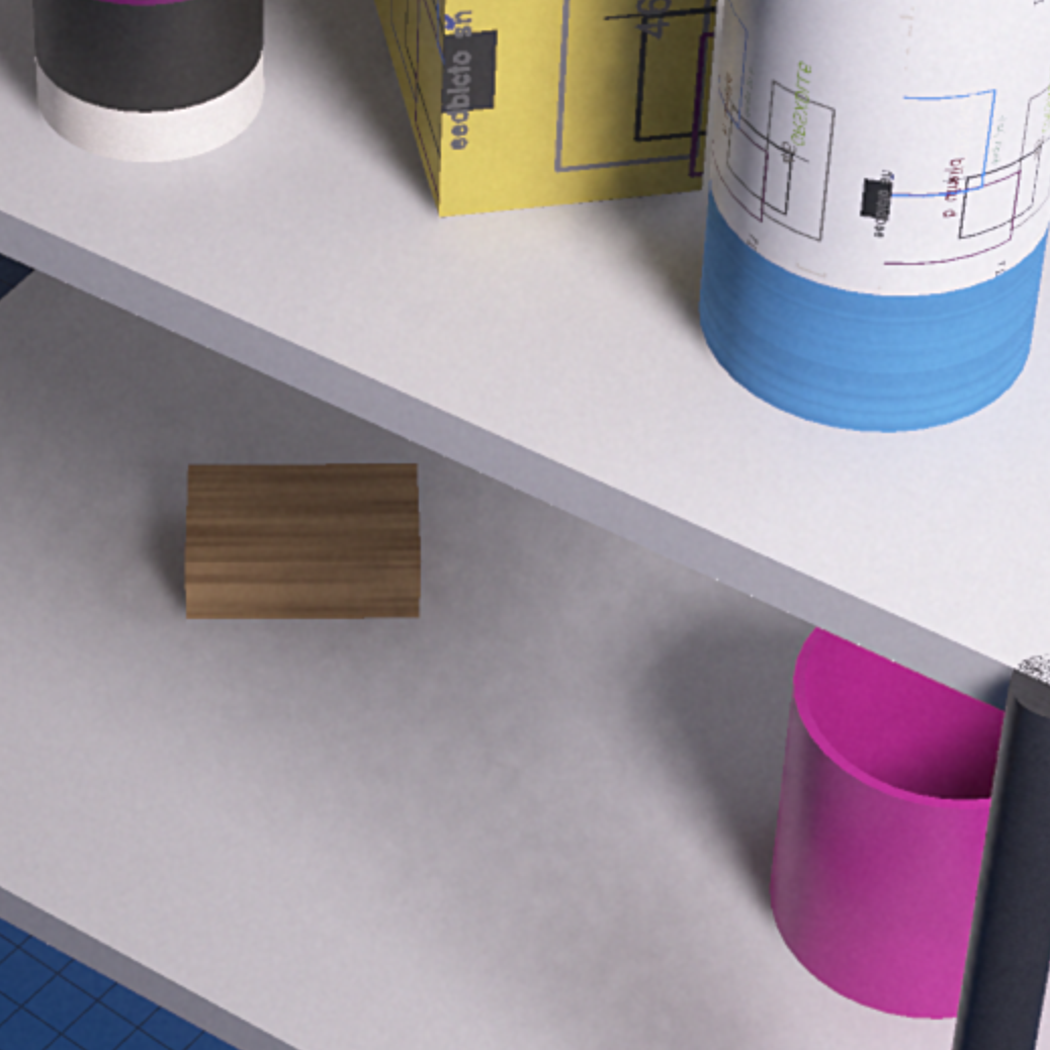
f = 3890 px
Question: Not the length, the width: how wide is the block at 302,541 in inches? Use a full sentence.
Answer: The block at 302,541 has a width of 1.9 inches.

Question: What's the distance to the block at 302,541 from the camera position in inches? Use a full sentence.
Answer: Relative to the camera, the block at 302,541 sits at a depth of 45.4 inches.

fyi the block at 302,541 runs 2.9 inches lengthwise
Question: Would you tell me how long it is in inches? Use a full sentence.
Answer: Along its longest axis, the block at 302,541 measures 2.9 inches.

